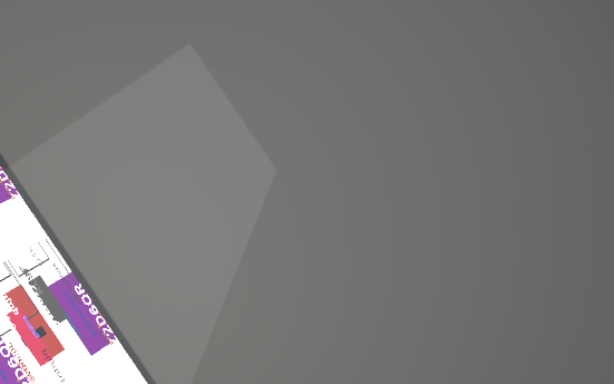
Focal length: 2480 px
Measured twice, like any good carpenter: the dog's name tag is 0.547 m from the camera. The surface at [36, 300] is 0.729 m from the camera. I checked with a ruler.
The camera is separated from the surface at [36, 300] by 0.729 m.
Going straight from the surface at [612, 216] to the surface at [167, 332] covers 0.143 m.
